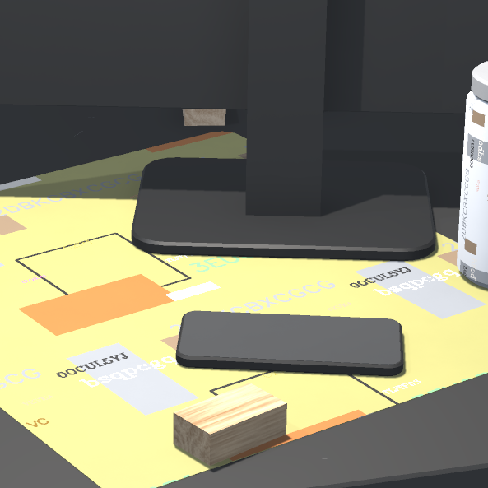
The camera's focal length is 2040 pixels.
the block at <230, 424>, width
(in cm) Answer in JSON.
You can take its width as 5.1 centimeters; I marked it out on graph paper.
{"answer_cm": 5.1}

